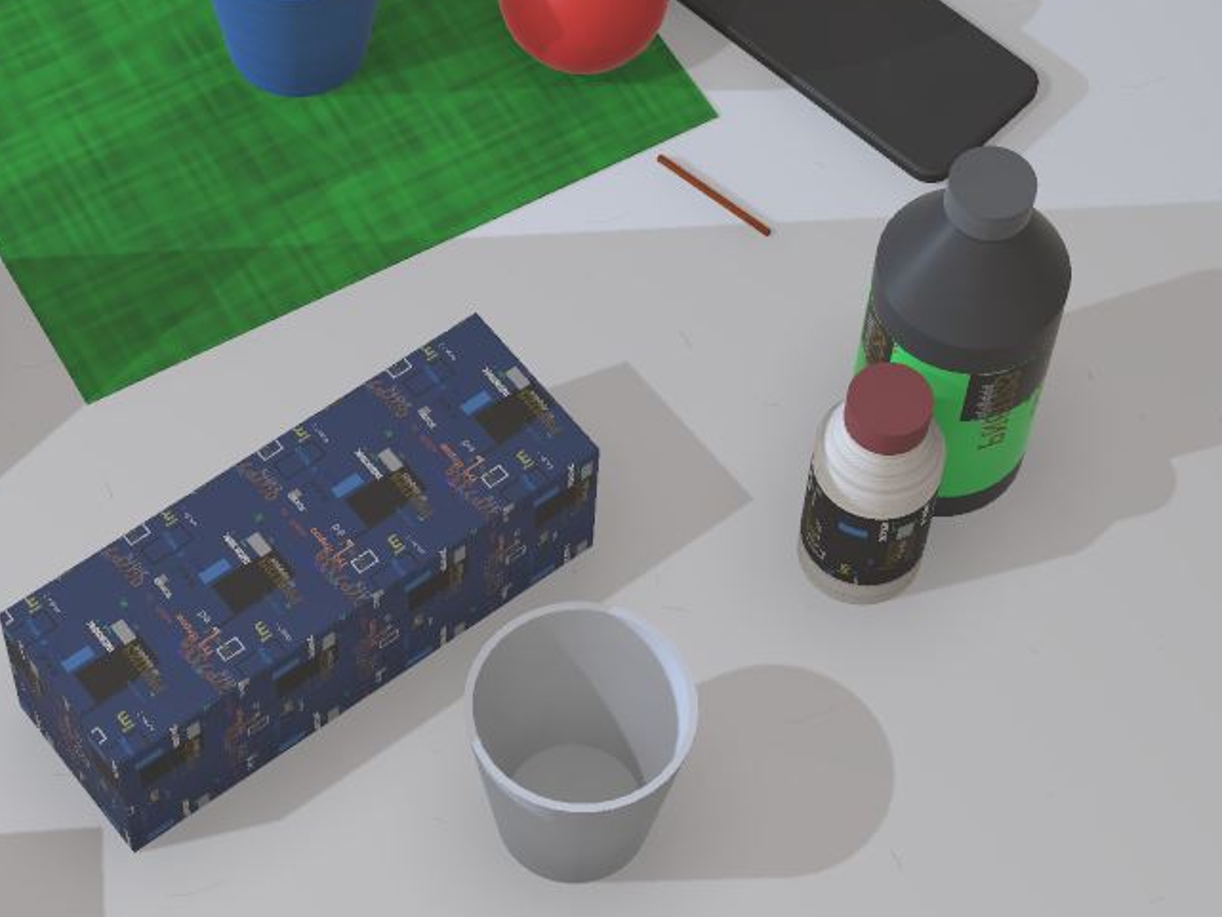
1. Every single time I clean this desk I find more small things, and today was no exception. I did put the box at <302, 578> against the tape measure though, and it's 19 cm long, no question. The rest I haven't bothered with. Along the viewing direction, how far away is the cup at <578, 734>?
110 cm
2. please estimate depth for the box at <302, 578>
106.5 cm
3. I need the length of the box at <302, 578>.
19 cm
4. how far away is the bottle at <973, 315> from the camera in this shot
106.2 cm
